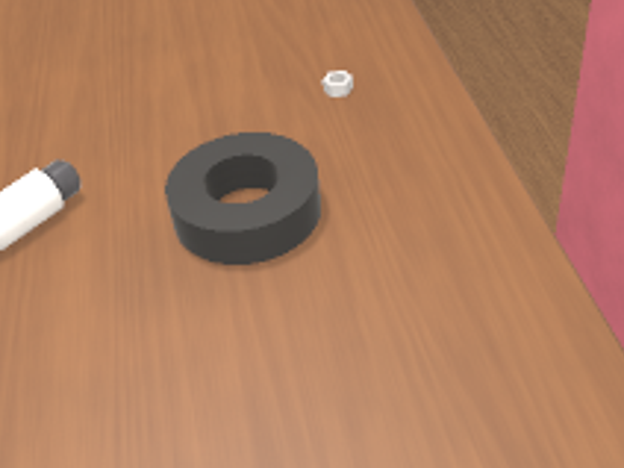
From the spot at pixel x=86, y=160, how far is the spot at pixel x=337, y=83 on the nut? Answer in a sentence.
Taking depth into account, the spot at pixel x=337, y=83 on the nut and the spot at pixel x=86, y=160 are 128 millimeters apart.
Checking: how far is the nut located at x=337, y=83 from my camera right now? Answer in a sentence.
The distance between the lens and the nut located at x=337, y=83 is 421 millimeters.
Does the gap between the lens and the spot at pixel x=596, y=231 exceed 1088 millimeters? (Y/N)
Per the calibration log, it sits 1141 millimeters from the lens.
Y
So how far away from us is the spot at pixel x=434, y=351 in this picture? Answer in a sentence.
The camera sees the spot at pixel x=434, y=351 at a depth of 332 millimeters.
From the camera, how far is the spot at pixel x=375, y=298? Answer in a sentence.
The spot at pixel x=375, y=298 has a depth from the camera of 354 millimeters.
